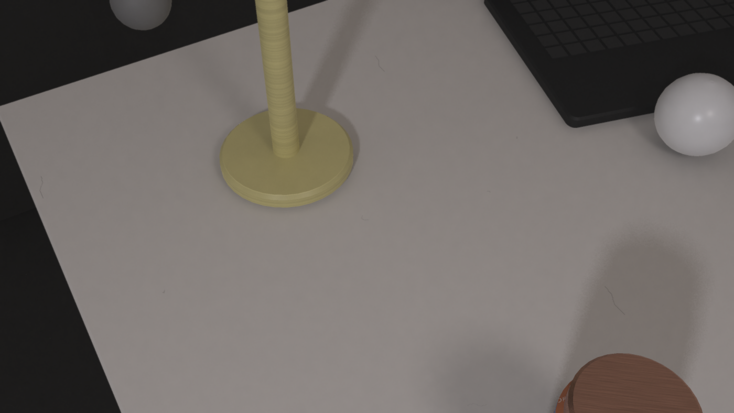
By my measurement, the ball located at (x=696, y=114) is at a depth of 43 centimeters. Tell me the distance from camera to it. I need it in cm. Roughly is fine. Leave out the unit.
43
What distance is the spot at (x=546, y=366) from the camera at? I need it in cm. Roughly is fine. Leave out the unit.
37
